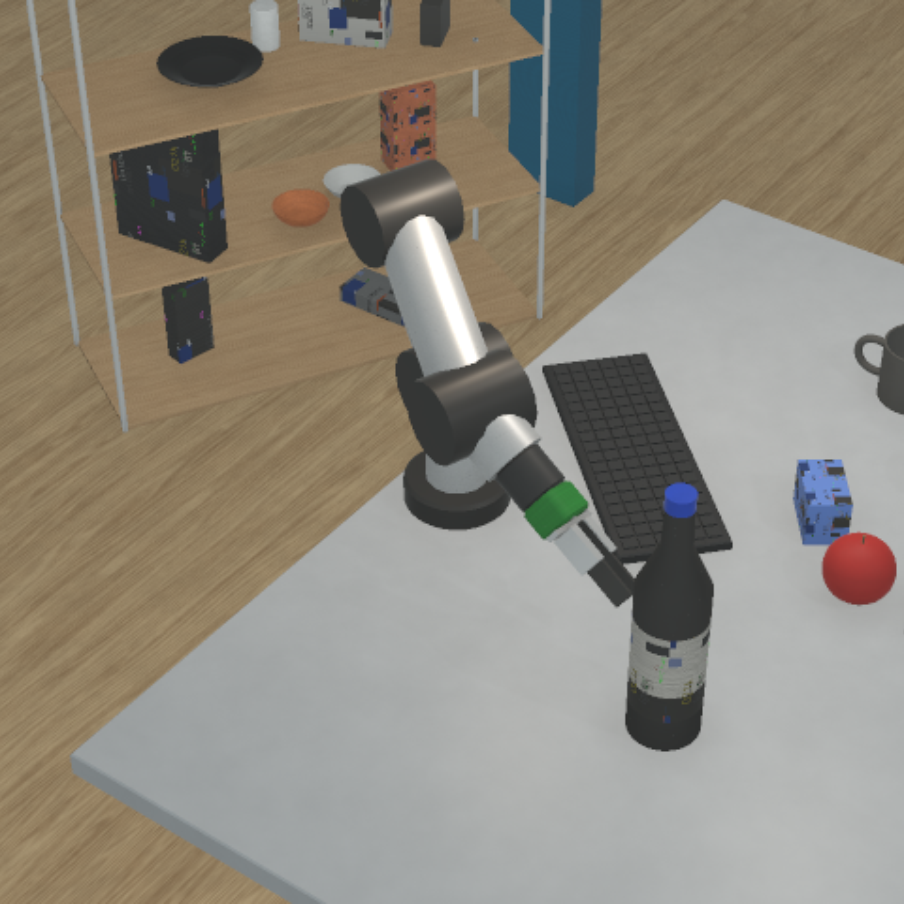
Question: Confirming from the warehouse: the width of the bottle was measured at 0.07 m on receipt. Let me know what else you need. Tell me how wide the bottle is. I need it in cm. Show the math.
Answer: Physical size: about 7.0 cm (given)
No estimate is needed, so the answer is 7.0 cm.
